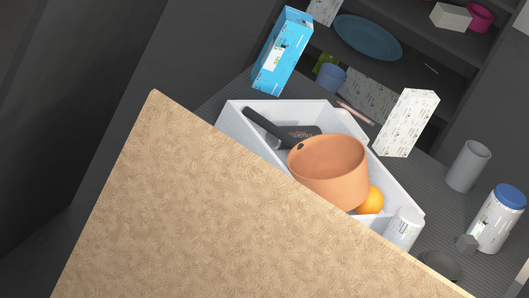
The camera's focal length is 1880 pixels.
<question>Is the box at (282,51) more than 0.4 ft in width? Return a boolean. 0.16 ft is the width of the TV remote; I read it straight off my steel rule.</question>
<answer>false</answer>
